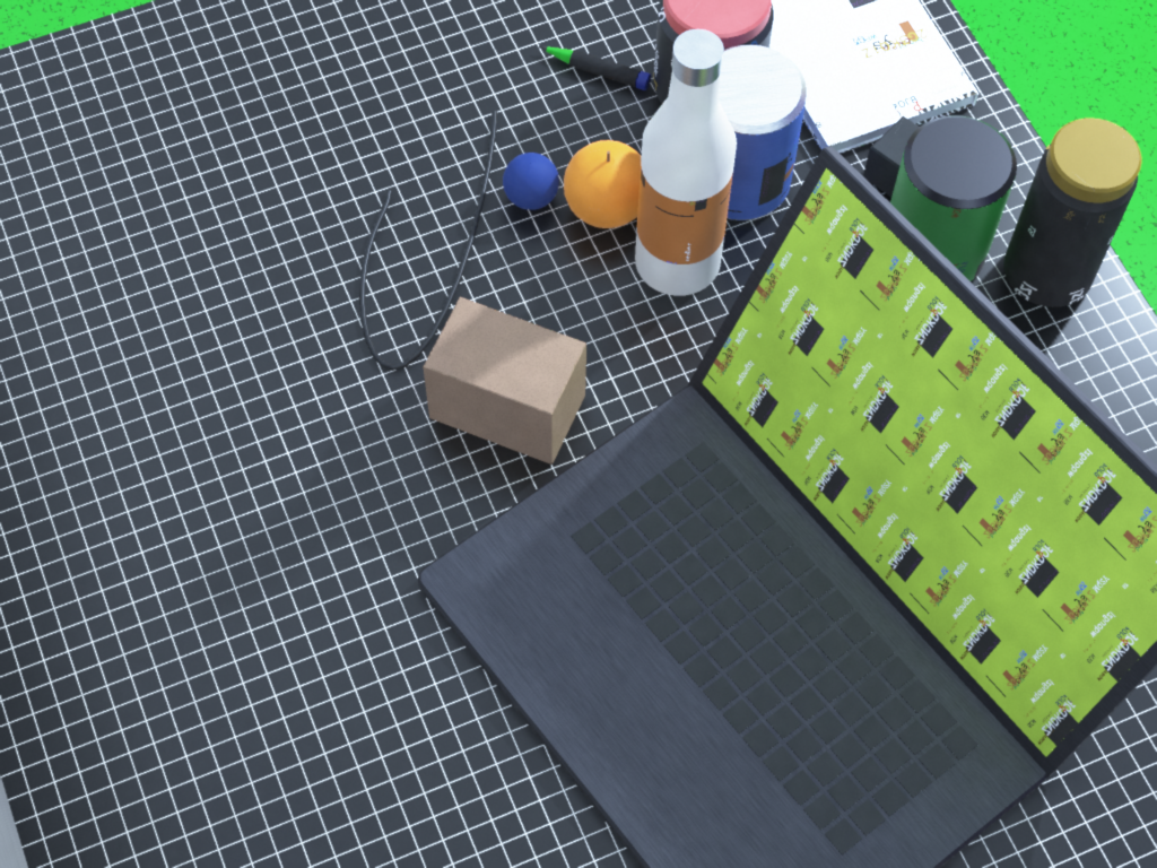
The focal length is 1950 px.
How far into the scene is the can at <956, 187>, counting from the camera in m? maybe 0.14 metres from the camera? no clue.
About 1.26 metres.
